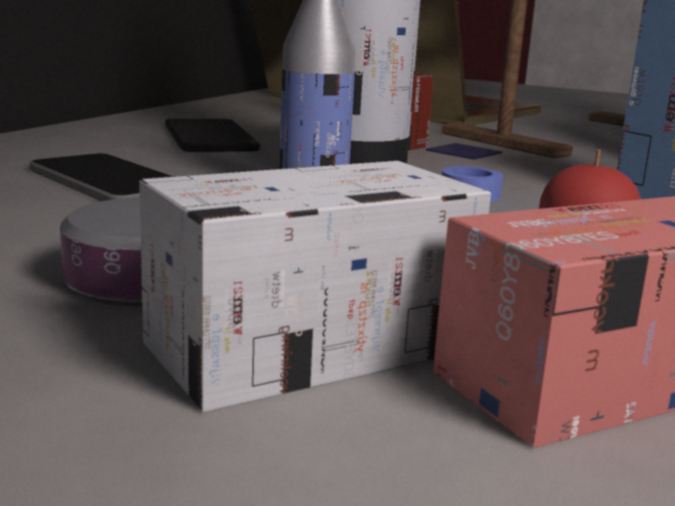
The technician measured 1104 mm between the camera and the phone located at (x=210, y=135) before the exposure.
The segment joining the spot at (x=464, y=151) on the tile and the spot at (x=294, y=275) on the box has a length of 767 mm.
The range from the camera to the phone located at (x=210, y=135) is 1104 mm.
